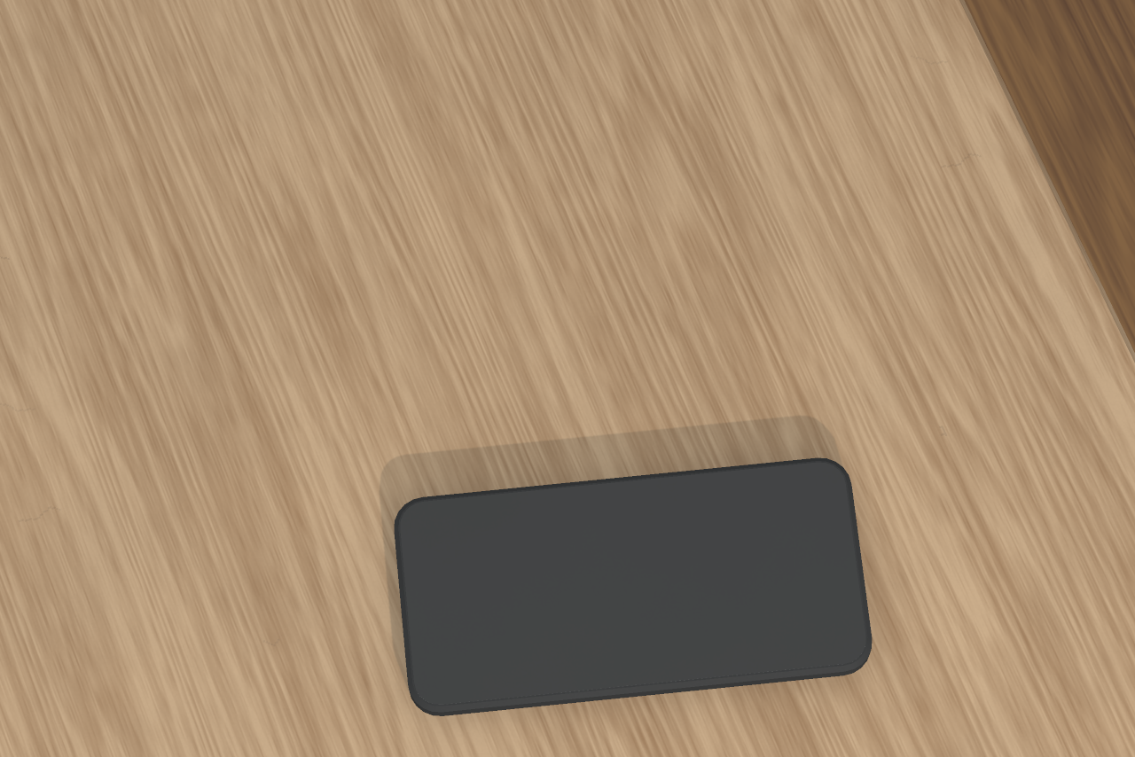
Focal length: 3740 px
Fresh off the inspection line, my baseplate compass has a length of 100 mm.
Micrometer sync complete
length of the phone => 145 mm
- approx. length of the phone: 145 mm
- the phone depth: 1175 mm
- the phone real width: 70 mm
